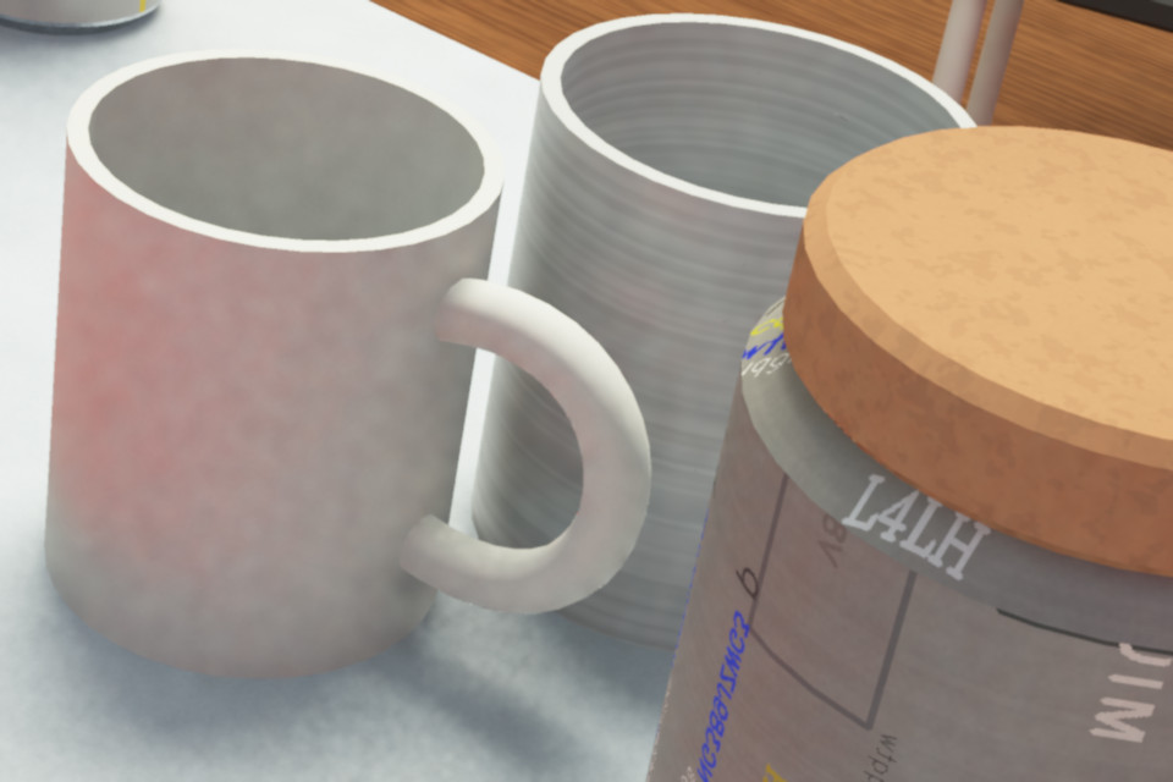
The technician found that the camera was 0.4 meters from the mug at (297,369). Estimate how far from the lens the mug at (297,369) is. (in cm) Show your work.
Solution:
Distance = 40.0 cm (your figure)
So the depth is 40.0 cm.
